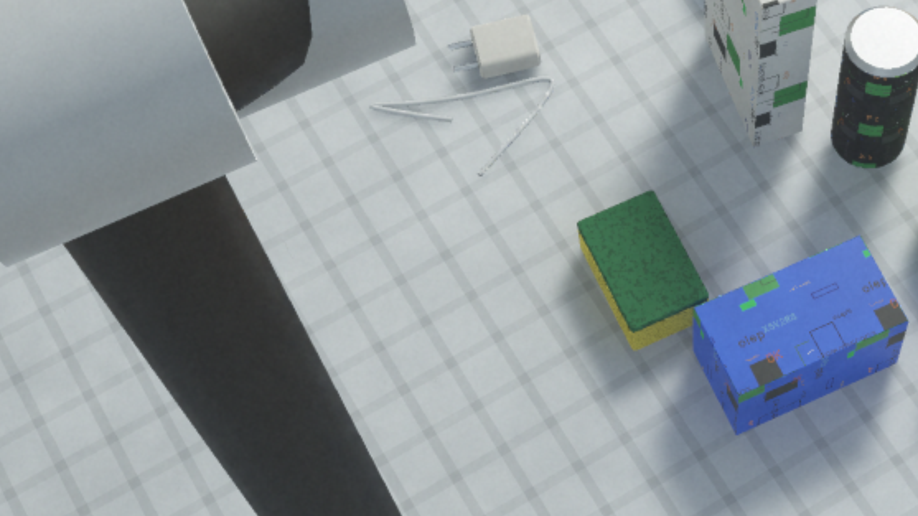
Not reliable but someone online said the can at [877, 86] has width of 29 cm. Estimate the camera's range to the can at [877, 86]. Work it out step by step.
Real size ≈ 5.0 cm
Edge pixels: (839, 79), (915, 95)
Size in pixels = √((915 - 839)² + (95 - 79)²) = 78 px
Focal length ≈ 1760 px
Distance from the camera = focal length × real size / size in pixels = 1760 × 5.0 / 78 = 112.8 cm
